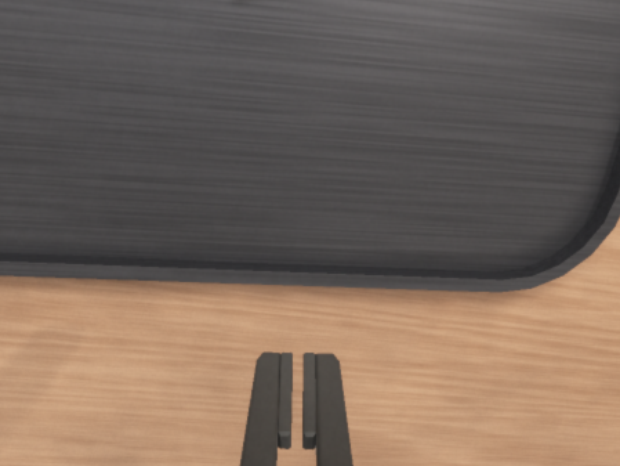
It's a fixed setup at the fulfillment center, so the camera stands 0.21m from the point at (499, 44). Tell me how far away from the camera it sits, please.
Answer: 0.21m
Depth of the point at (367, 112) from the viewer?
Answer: 0.21m
